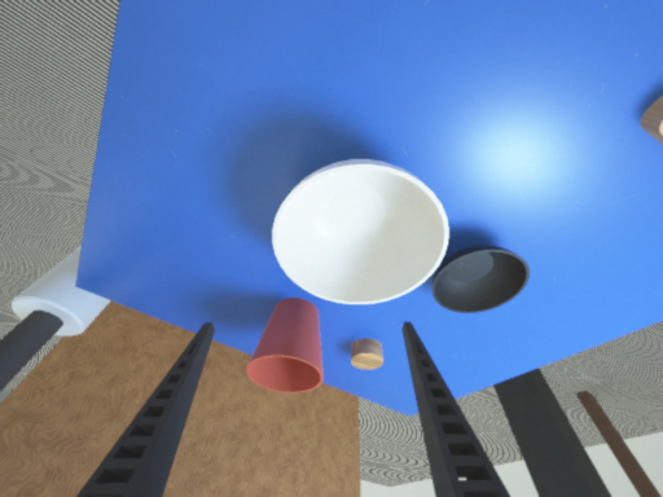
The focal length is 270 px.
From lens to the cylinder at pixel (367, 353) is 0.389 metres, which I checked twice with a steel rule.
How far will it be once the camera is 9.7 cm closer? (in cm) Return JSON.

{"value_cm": 29.2}

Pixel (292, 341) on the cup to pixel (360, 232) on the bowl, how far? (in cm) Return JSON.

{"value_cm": 14.1}

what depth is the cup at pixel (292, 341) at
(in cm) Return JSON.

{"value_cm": 29.6}

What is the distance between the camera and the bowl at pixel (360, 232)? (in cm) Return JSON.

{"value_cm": 28.1}

